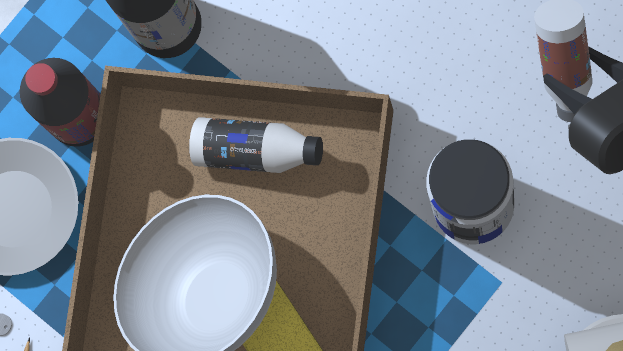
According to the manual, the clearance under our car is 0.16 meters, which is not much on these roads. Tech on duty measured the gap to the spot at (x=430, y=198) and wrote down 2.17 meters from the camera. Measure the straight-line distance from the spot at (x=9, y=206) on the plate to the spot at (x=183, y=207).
~0.21 meters
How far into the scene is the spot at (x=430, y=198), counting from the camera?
2.17 meters
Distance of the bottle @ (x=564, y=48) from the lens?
~2.06 meters
